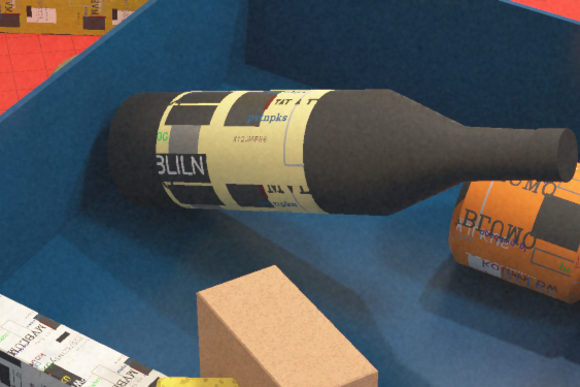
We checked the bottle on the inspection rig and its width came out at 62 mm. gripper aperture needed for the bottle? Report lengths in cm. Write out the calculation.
Real span ≈ 6.2 cm, as given
No estimate is needed, so the answer is 6.2 cm.
